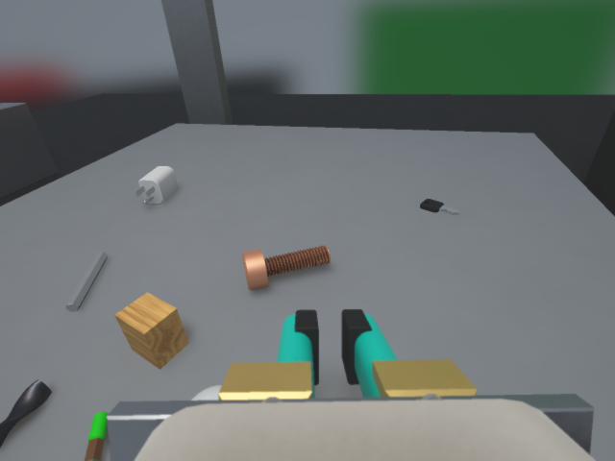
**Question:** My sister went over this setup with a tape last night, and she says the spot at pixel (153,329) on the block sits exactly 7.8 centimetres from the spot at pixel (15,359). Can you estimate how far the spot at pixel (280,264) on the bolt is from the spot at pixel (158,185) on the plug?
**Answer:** 15.3 centimetres

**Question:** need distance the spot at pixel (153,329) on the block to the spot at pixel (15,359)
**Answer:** 7.8 centimetres

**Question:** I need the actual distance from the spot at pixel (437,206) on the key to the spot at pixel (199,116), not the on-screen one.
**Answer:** 103.7 centimetres

